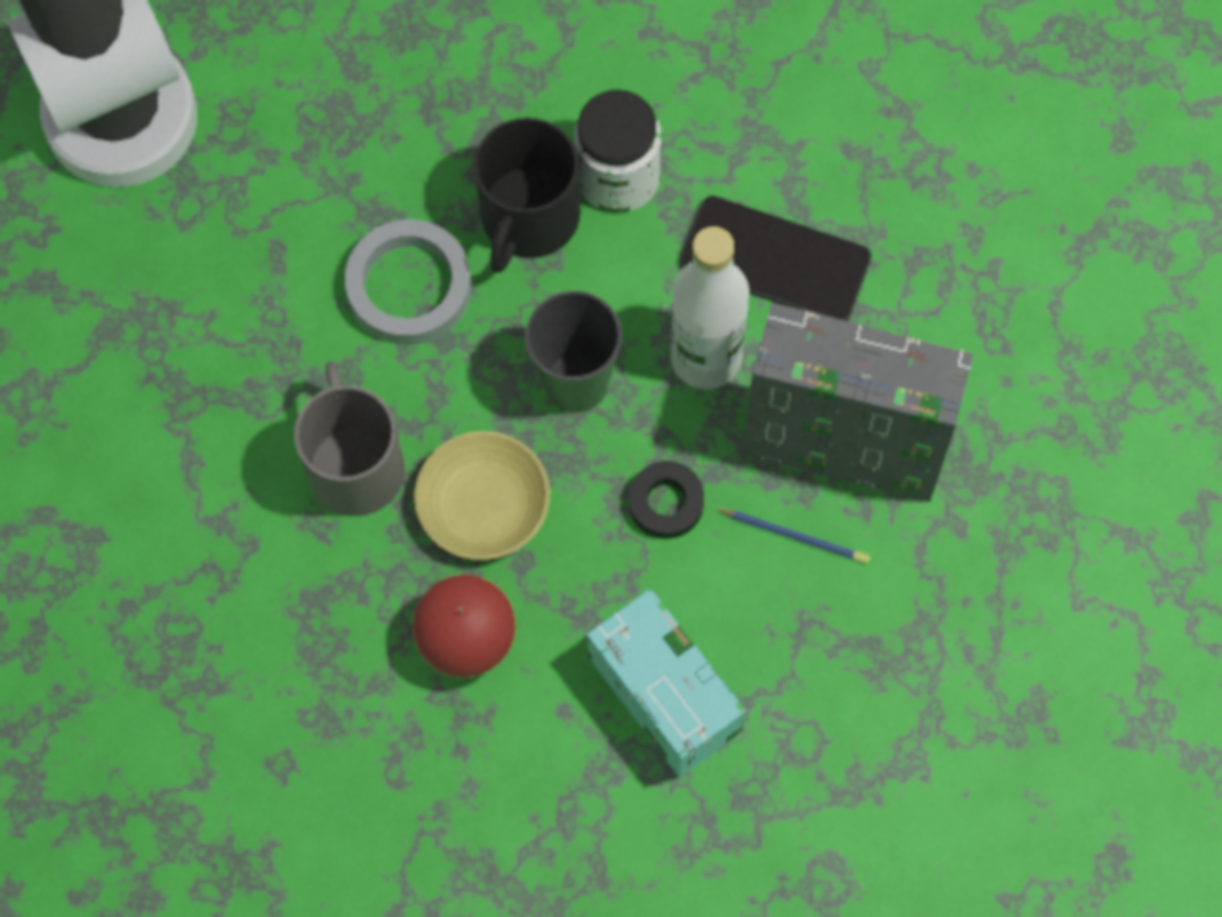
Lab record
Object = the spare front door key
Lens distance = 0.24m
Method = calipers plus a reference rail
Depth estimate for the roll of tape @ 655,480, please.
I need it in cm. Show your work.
Real span: about 6.1 cm
Opposite edges: (629, 499), (703, 499)
Span in pixels = 703 - 629 = 74 px
Focal length: about 2670 px
Depth = focal length * real span / span in pixels = 2670 * 6.1 / 74 = 220.1 cm
